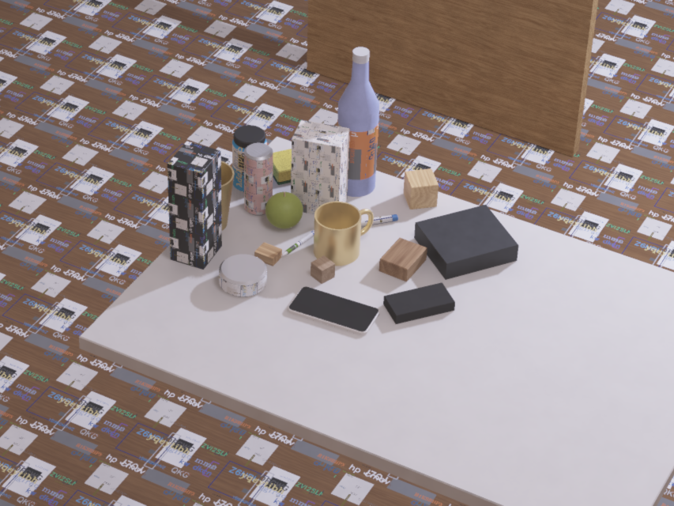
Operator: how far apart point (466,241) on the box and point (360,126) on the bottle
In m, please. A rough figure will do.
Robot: Around 0.3 m.
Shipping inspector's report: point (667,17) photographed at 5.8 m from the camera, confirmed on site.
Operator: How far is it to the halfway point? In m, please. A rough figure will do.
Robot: Going by the figure you gave, it's 2.9 m.
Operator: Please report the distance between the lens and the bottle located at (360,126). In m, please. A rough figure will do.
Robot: The camera is 3.6 m from the bottle located at (360,126).
